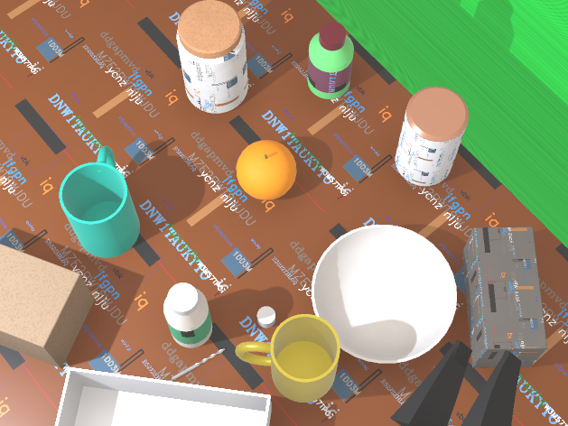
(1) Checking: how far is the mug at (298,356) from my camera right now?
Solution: 106.7 centimeters
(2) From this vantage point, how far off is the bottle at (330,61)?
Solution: 112.1 centimeters
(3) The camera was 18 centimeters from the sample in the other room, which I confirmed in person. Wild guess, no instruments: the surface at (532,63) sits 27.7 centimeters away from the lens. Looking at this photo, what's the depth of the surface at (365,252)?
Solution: 110.3 centimeters
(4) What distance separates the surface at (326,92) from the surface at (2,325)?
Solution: 45.3 centimeters
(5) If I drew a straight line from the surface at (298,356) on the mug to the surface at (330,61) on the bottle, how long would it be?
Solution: 33 centimeters
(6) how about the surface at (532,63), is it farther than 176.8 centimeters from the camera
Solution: no
